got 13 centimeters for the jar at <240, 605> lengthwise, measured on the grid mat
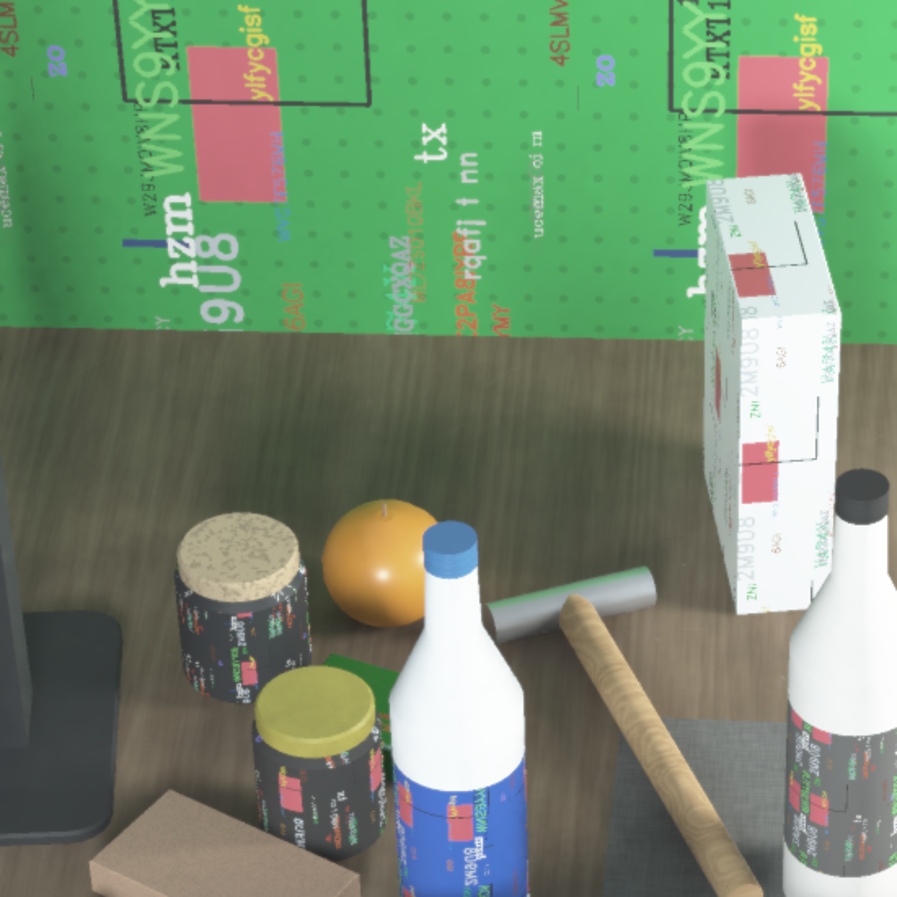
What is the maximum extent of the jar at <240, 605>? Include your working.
Real span = 13.0 cm (as stated)
No estimate is needed, so the answer is 13.0 cm.
